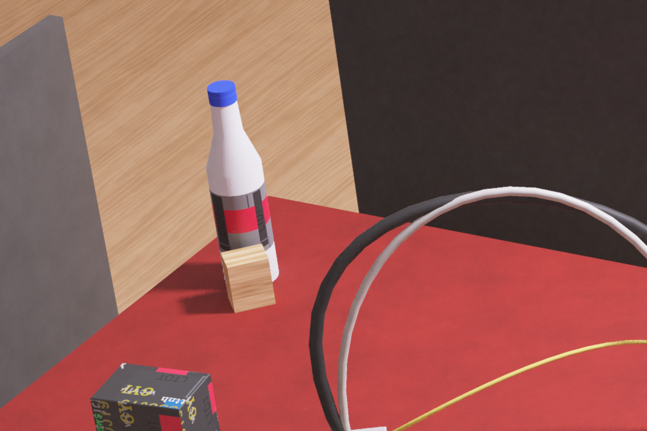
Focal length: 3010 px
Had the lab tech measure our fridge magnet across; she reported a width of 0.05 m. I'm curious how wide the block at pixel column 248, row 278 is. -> 0.05 m
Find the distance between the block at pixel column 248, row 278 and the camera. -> 3.21 m
